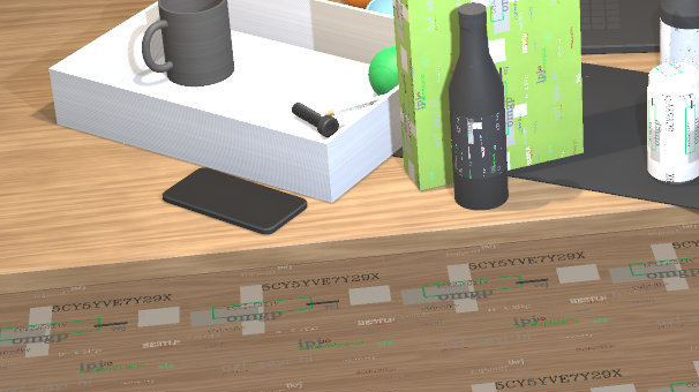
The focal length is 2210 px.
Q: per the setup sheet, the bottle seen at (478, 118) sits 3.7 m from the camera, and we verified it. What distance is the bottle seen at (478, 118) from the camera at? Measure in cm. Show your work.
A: Distance = 370.0 cm (from the question)
So the depth is 370.0 cm.
